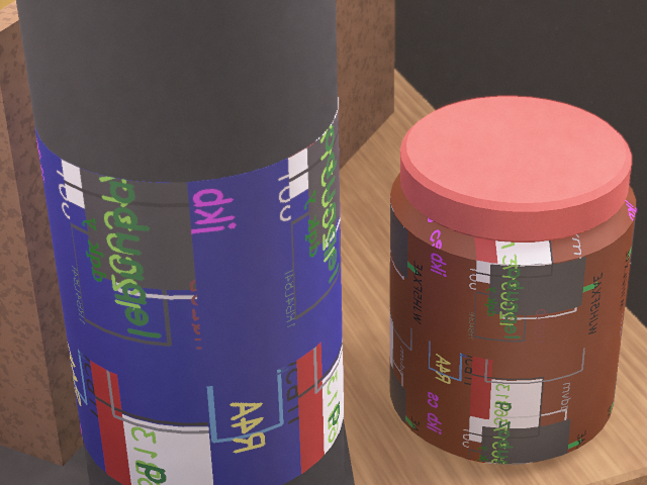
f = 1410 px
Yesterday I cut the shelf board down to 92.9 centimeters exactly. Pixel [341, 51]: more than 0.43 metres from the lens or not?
Yep.
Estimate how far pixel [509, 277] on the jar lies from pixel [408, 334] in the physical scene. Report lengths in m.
Roughly 0.053 metres.
